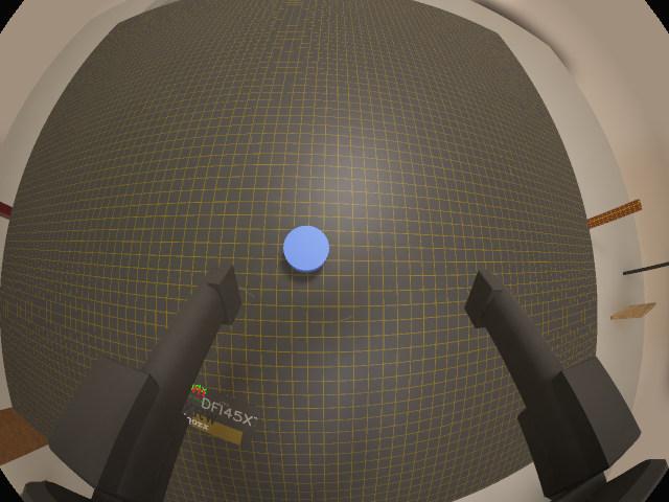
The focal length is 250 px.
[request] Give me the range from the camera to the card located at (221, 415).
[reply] 0.191 m
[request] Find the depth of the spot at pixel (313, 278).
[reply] 0.231 m
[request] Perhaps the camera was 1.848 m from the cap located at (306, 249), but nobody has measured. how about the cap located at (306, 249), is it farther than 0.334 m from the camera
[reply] No
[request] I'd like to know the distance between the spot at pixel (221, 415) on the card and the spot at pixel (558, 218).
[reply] 0.543 m
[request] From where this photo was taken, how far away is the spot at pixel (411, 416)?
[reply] 0.212 m
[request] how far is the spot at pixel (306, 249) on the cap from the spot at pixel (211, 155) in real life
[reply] 0.16 m
